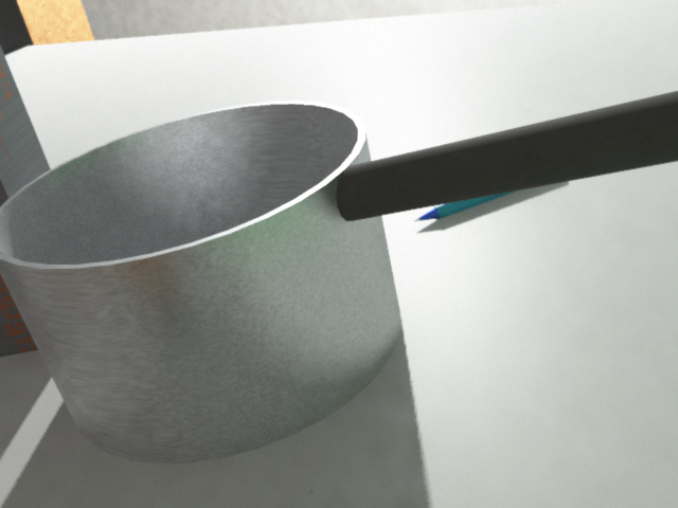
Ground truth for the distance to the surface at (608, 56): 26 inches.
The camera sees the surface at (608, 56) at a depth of 26 inches.
